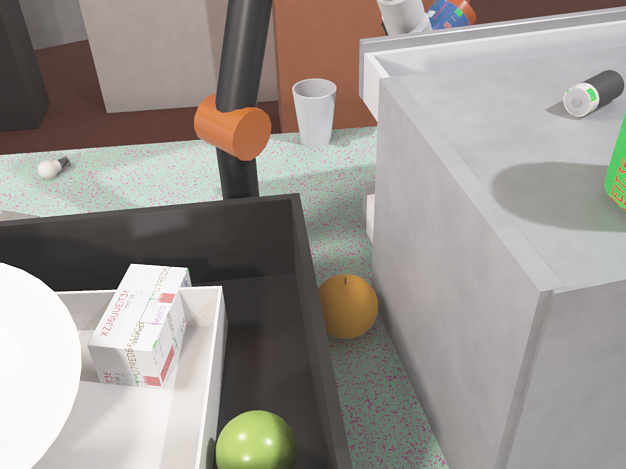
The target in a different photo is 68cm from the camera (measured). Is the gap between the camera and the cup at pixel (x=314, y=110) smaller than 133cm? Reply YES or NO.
YES.

